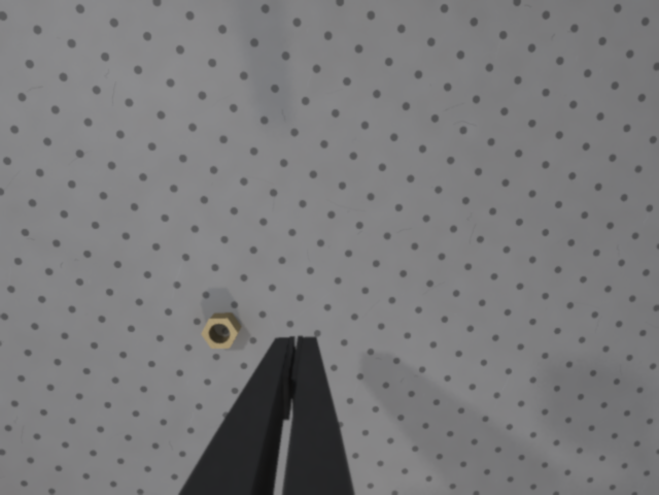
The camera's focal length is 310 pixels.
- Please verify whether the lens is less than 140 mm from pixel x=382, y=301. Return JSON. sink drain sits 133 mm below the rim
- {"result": false}
